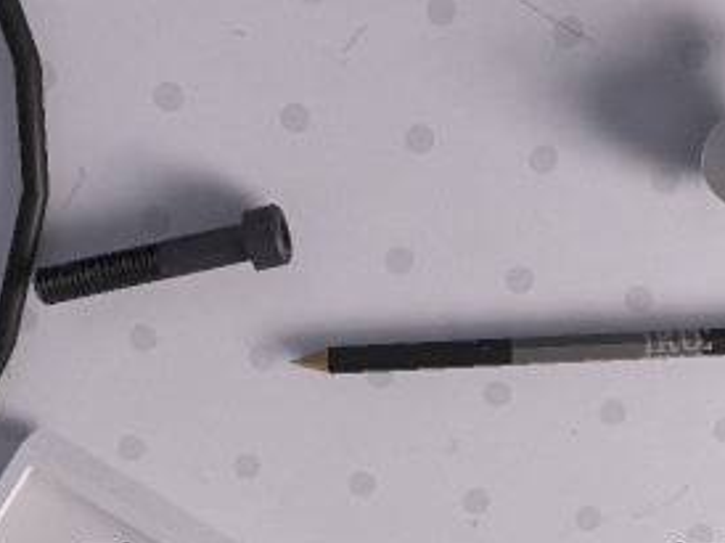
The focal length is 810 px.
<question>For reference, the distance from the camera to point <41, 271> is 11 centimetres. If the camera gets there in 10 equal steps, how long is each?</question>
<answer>1.1 centimetres.</answer>
